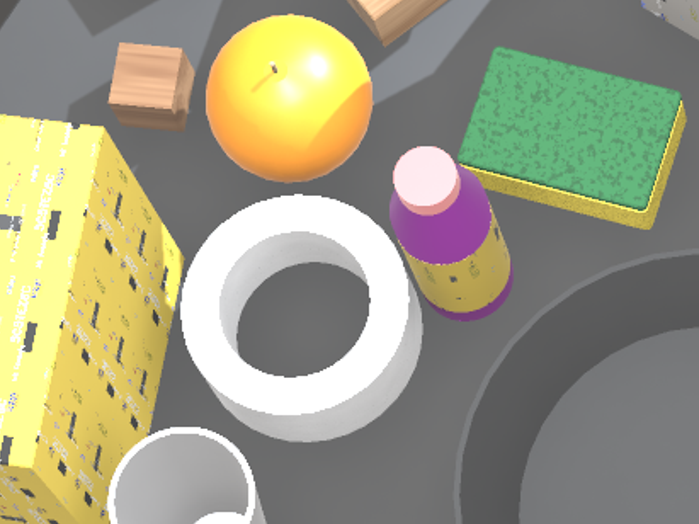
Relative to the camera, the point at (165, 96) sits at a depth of 2.1 m.
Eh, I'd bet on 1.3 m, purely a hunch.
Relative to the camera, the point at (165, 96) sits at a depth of 2.1 m.
